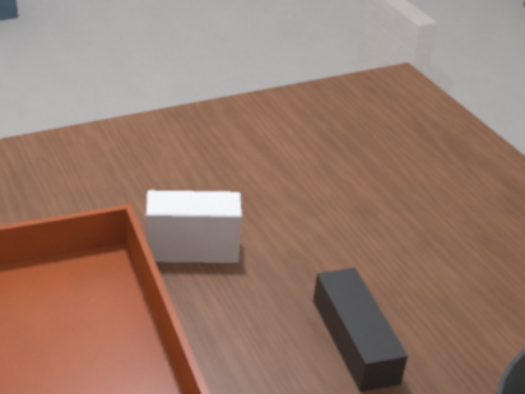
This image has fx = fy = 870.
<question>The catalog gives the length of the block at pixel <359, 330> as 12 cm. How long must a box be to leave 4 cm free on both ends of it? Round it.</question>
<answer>20 cm.</answer>
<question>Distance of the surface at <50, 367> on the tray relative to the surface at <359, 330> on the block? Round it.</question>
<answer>27 cm.</answer>
